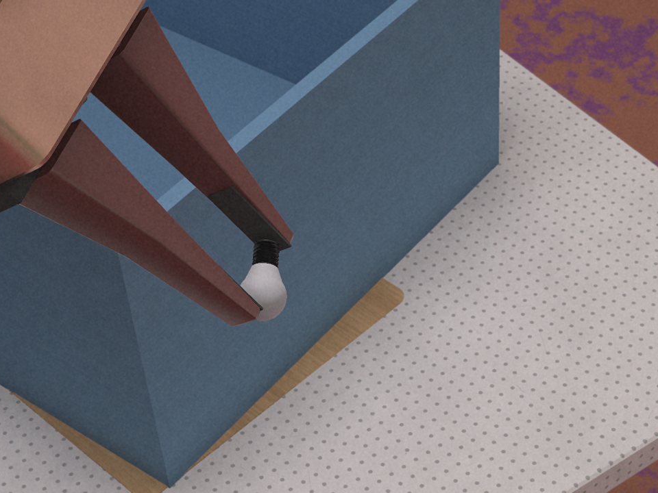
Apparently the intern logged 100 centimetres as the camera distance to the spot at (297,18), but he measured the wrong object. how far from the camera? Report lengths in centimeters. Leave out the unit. 132
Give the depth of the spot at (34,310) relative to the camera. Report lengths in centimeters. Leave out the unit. 104
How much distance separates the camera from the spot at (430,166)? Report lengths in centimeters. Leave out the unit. 119
